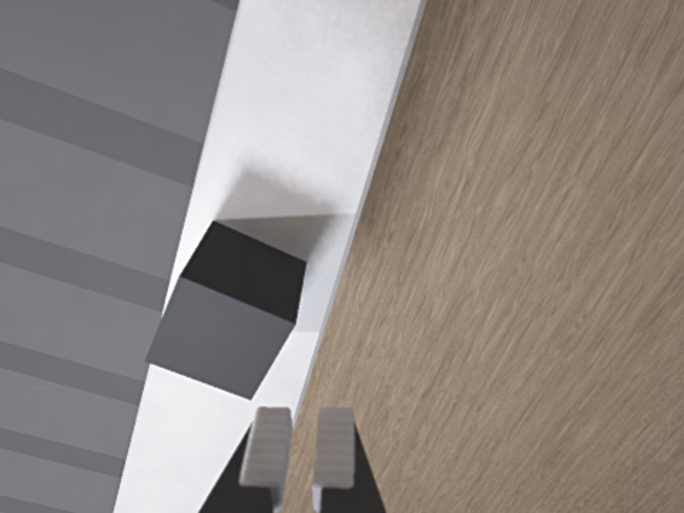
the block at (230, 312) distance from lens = 141 mm
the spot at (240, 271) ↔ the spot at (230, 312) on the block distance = 15 mm
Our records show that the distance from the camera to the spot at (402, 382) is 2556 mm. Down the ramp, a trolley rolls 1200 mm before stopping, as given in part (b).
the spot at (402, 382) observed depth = 2556 mm
